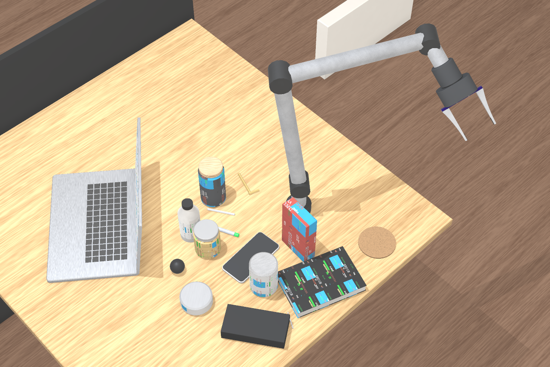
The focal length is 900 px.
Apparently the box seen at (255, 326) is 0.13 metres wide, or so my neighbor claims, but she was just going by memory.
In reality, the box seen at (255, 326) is 0.09 metres wide.
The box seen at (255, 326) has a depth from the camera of 2.27 metres.
